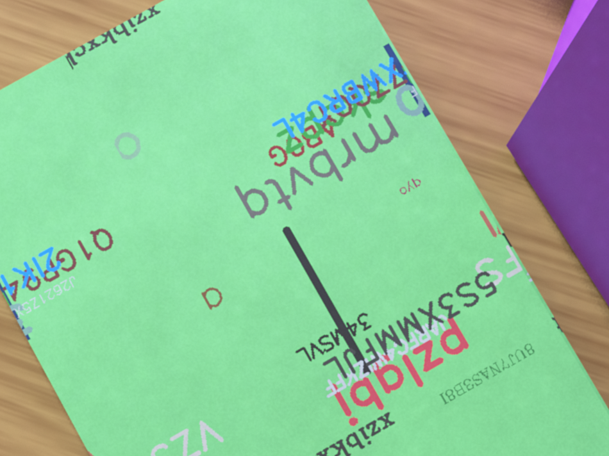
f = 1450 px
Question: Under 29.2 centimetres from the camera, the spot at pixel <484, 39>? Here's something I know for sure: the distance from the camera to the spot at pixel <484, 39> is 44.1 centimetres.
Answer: Nope.

